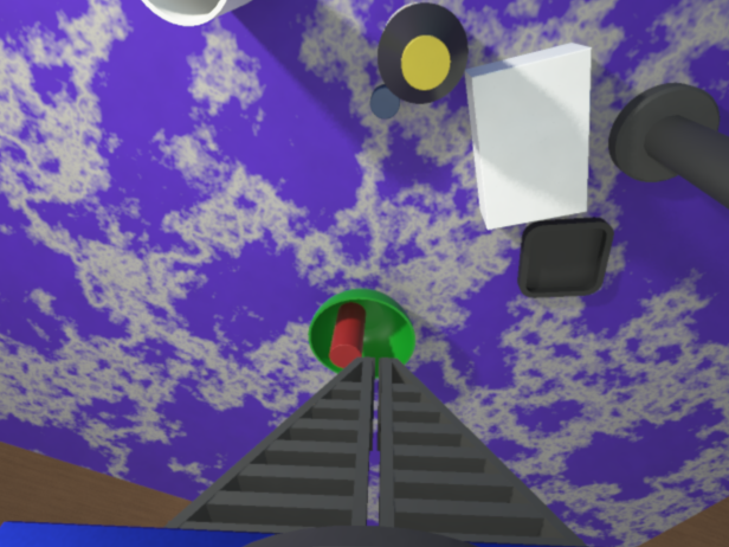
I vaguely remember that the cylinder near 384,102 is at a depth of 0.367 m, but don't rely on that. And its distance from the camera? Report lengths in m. Roughly 0.403 m.
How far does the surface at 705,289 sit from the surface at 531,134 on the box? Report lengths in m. Roughly 0.322 m.
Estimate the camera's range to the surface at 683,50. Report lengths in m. Roughly 0.382 m.
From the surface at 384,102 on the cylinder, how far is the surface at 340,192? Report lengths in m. Roughly 0.111 m.
